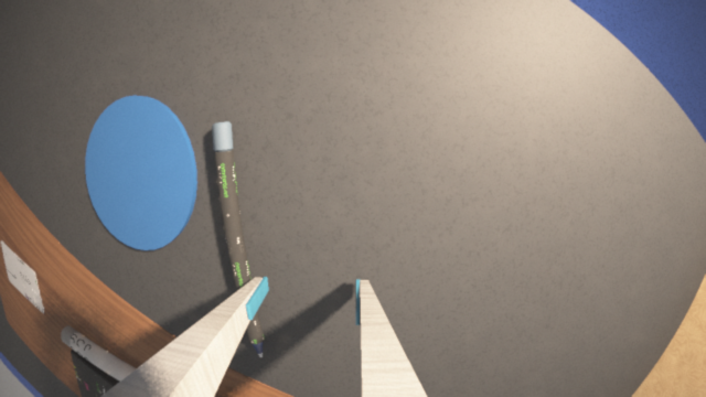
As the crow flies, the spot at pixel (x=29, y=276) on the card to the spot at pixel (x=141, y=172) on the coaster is 9 inches.
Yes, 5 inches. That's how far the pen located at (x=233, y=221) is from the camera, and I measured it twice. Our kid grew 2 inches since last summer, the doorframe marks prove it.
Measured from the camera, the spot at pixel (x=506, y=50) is 5 inches away.
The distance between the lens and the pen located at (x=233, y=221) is 5 inches.
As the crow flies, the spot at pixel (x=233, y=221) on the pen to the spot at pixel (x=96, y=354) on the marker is 7 inches.
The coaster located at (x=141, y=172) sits 5 inches from the camera.
